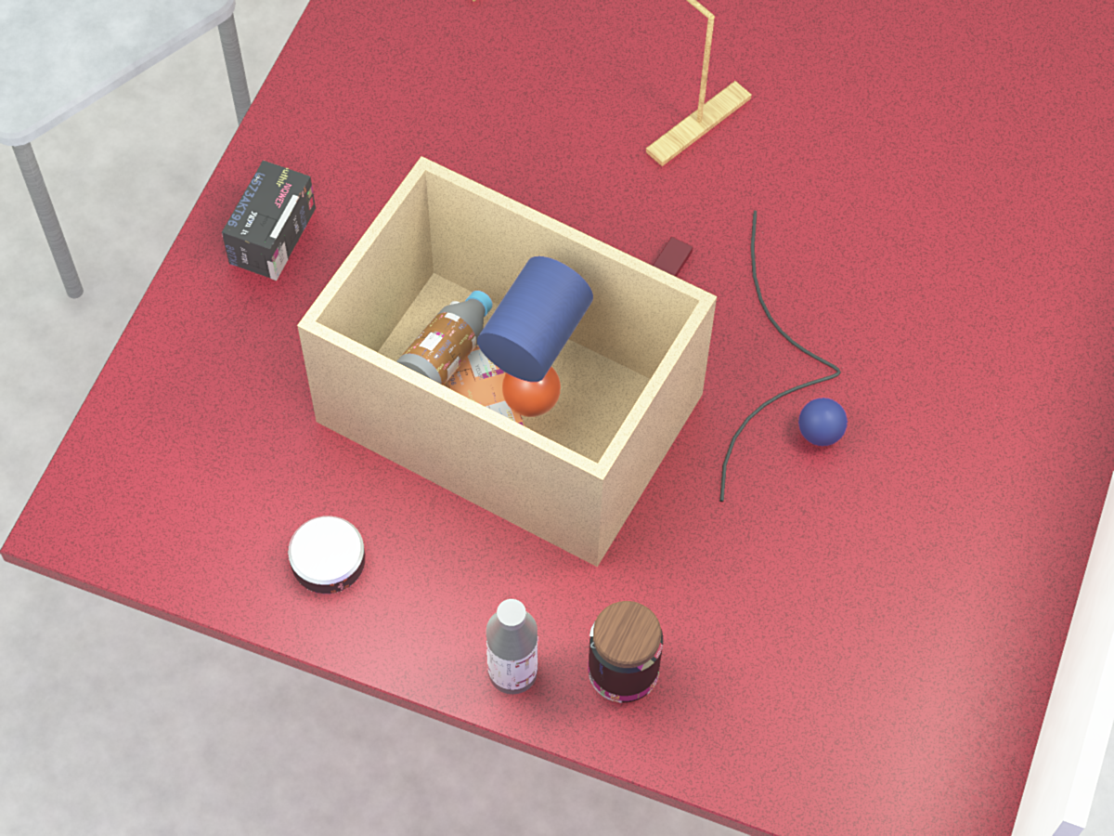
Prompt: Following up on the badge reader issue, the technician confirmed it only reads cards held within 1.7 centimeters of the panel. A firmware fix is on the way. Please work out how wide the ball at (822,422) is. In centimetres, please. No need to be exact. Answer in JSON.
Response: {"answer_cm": 6}

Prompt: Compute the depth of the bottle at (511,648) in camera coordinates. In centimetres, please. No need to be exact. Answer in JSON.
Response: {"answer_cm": 216}

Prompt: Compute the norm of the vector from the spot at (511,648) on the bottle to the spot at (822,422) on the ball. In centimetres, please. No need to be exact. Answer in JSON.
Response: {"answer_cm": 48}

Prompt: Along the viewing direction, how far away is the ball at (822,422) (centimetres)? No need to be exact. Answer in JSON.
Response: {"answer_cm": 237}

